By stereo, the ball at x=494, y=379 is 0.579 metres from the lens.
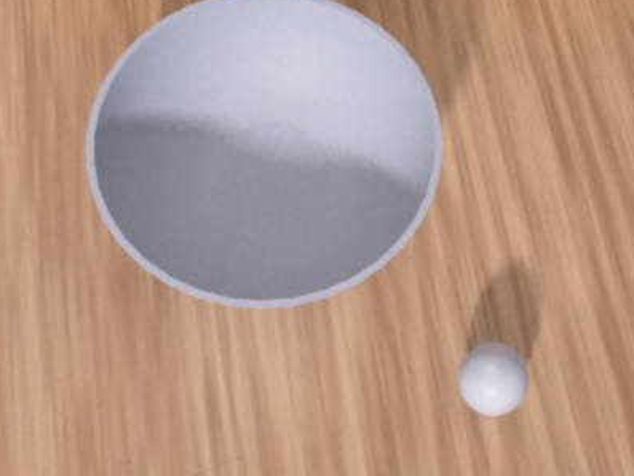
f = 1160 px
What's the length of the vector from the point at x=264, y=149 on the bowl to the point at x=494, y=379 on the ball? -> From the point at x=264, y=149 on the bowl to the point at x=494, y=379 on the ball it is 0.185 metres.
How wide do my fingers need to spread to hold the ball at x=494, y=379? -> The ball at x=494, y=379 measures 0.035 metres across.
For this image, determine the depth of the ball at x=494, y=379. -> In camera coordinates, the ball at x=494, y=379 has a depth of 0.579 metres.
